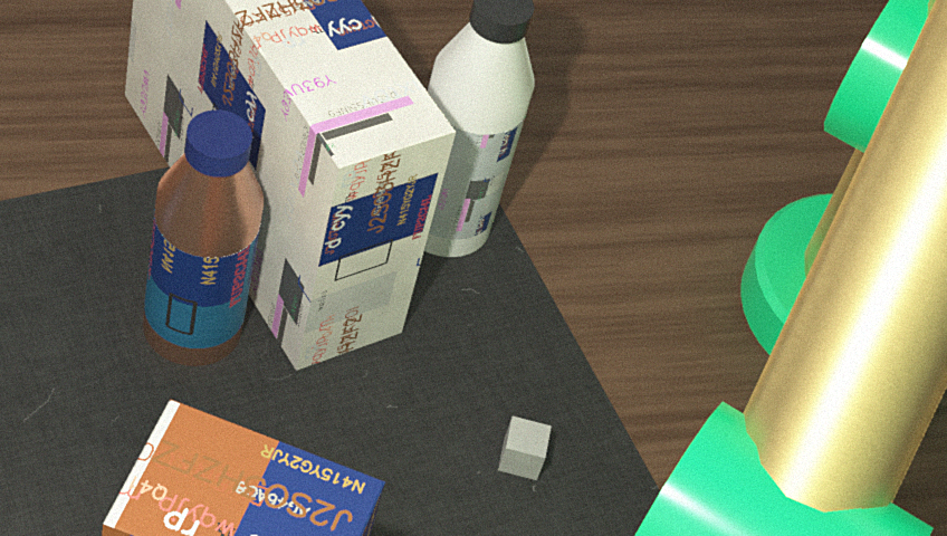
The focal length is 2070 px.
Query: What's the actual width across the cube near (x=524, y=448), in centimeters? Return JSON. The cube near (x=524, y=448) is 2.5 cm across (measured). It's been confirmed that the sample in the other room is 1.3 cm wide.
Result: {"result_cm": 2.5}
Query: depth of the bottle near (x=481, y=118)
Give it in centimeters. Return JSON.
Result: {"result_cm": 122.7}
